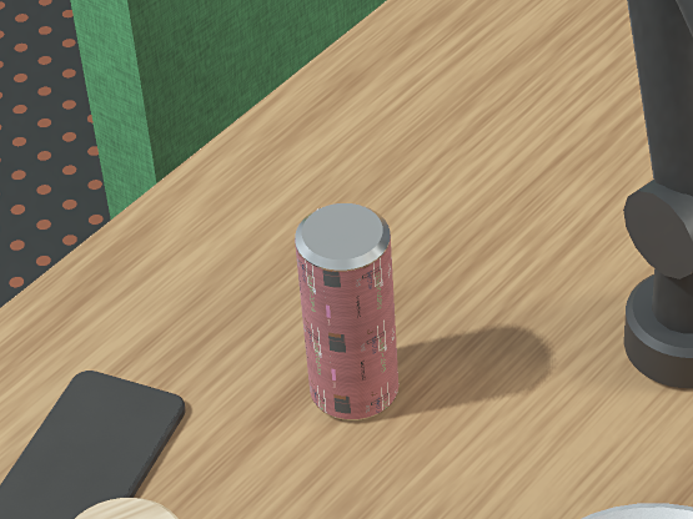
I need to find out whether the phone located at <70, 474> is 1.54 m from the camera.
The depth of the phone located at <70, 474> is 1.25 m.
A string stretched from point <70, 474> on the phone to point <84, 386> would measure 0.07 m.
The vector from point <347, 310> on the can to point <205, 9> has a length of 1.2 m.
